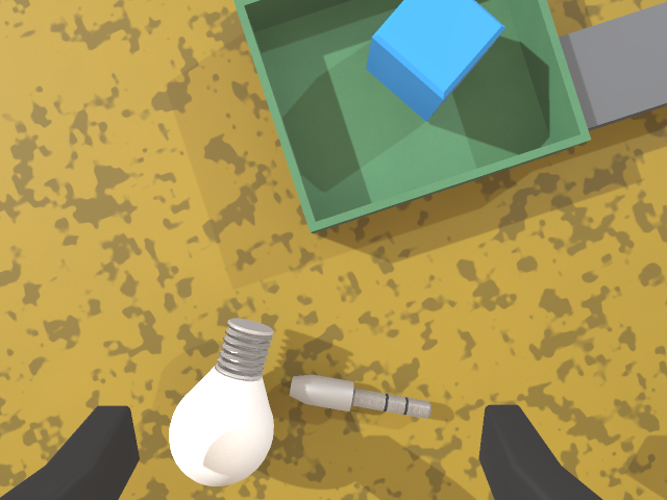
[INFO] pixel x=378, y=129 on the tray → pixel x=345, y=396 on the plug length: 100 millimetres
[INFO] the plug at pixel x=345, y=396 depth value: 171 millimetres
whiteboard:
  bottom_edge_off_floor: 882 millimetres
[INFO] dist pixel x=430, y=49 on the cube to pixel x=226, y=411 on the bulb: 132 millimetres
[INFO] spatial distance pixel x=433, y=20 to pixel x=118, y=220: 133 millimetres
